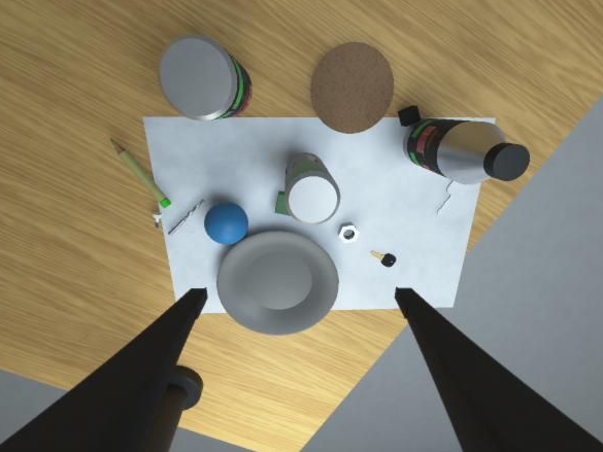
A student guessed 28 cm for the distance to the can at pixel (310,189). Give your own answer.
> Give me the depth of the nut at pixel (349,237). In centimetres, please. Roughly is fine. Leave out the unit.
43
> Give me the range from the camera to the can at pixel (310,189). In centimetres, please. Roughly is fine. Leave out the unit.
27
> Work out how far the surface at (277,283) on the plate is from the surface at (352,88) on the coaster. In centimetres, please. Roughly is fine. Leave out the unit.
29
